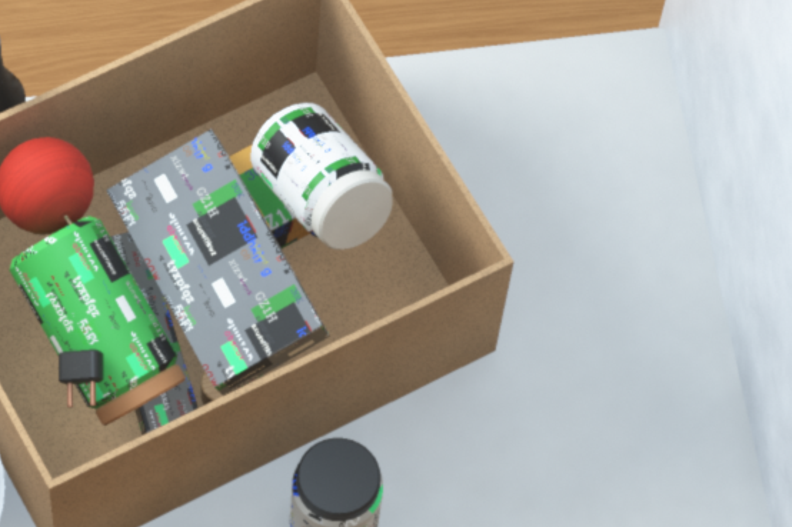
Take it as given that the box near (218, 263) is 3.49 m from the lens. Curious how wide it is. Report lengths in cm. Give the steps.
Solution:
Depth ~ 349.0 cm (your figure)
Endpoints: (163, 293), (271, 232)
Apparent span = sqrt((271 - 163)**2 + (293 - 232)**2) = 124 px
Focal length ~ 3240 px
True span = depth * apparent span / focal length = 349.0 * 124 / 3240 = 13.4 cm
